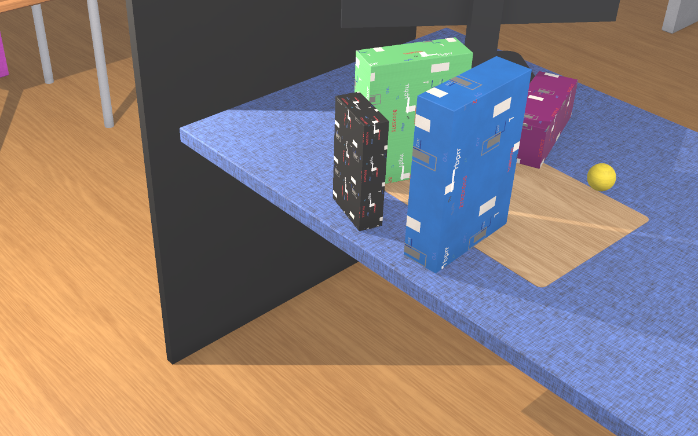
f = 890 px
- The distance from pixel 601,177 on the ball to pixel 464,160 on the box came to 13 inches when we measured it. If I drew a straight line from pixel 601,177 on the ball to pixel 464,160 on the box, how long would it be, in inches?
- 13 inches
